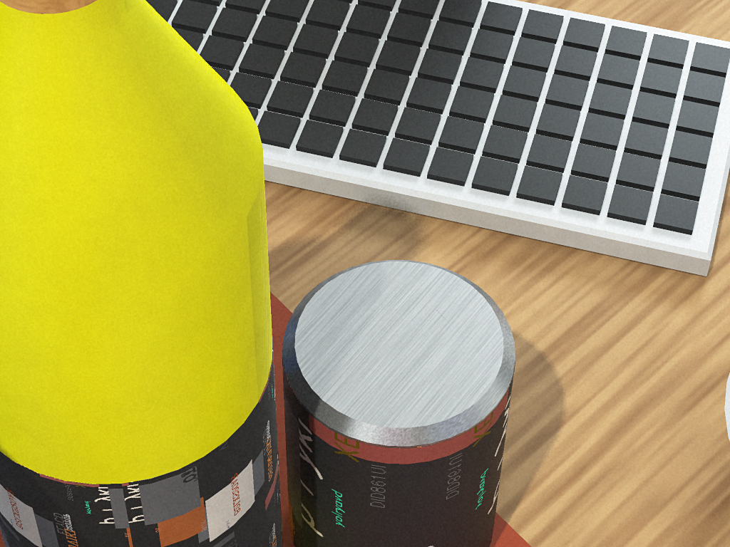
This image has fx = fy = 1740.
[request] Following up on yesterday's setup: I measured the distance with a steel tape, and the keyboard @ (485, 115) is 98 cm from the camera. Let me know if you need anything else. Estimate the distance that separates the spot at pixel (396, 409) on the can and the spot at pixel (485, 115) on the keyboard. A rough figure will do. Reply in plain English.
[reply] I get 32 cm.
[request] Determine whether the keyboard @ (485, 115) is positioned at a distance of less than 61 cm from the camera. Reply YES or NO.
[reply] NO
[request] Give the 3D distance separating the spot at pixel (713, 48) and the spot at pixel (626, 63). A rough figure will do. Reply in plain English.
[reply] It comes to 5 cm.
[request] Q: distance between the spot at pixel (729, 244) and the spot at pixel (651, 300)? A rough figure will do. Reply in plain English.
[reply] I get 6 cm.
